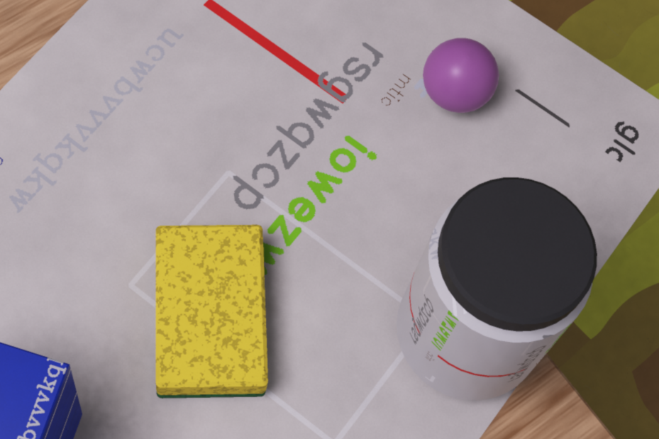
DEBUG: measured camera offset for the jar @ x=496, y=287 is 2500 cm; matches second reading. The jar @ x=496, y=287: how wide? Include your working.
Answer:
2500 cm can't be right, so I'll go by the picture.
Distance from the camera ≈ 65.6 cm
Edges: (422, 253), (568, 325)
Span in pixels = sqrt((568 - 422)^2 + (325 - 253)^2) = 163 px
Focal length ≈ 1410 px
True span = distance from the camera * span in pixels / focal length = 65.6 * 163 / 1410 = 7.6 cm
